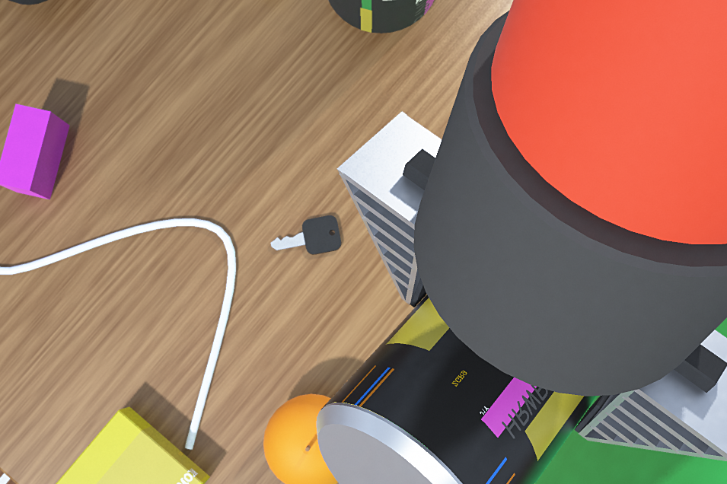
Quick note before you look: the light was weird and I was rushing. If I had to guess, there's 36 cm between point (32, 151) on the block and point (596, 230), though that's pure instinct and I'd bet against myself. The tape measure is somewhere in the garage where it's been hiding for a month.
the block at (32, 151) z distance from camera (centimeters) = 58.4
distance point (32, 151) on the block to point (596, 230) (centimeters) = 48.6
